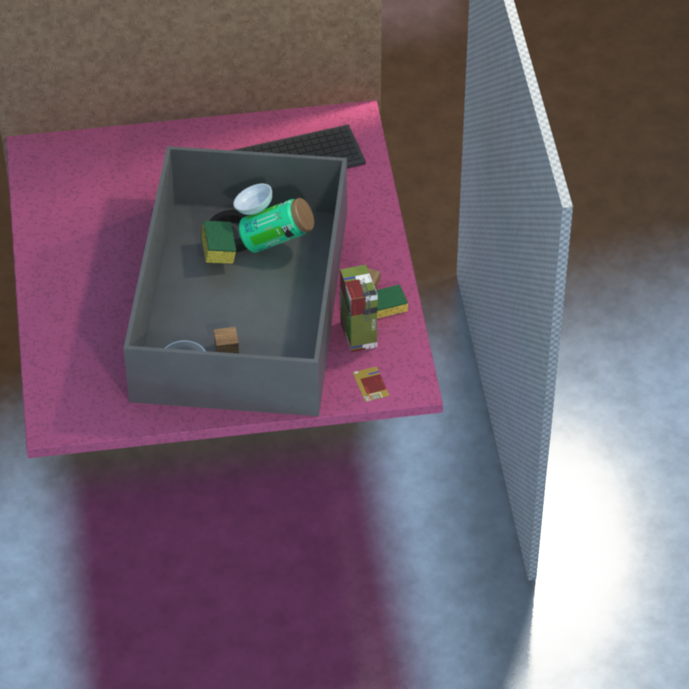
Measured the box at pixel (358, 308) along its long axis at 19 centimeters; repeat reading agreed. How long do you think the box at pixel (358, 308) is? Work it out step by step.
True size ≈ 19.0 cm, as given
There's nothing to calculate: the length is 19.0 cm.
